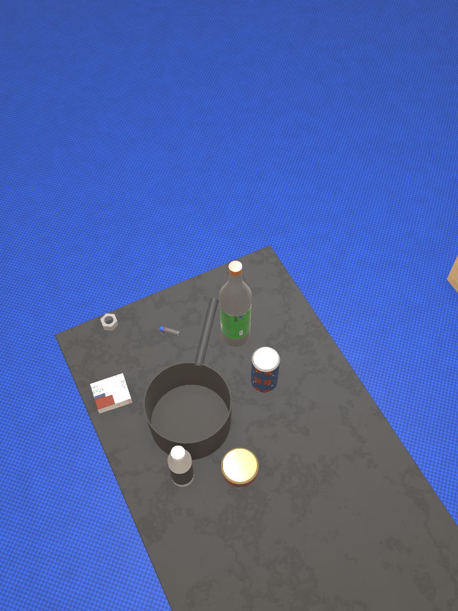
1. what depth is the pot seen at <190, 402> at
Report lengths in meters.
approximately 1.68 meters
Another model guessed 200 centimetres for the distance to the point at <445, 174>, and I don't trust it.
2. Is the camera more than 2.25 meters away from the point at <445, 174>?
yes
